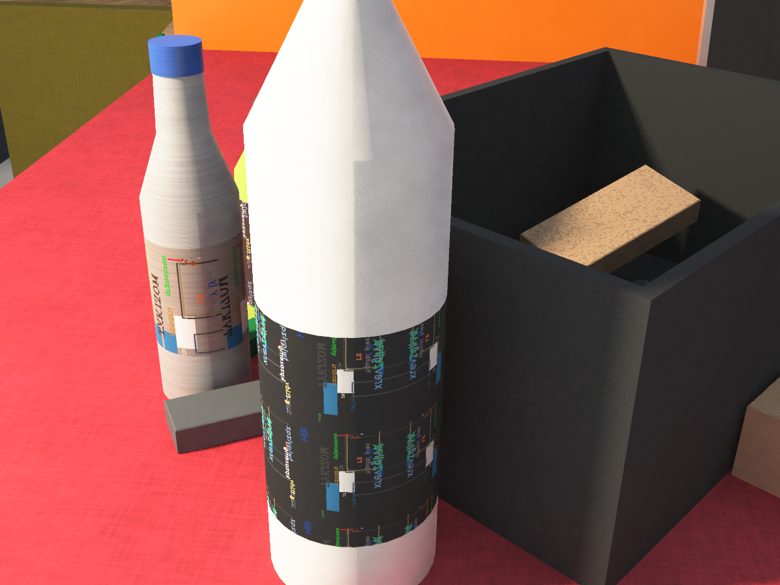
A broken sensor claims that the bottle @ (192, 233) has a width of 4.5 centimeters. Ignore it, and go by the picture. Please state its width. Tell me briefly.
Approximately 5.8 centimeters.
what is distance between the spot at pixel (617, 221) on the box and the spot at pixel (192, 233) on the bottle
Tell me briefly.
Estimated: 31.6 centimeters.
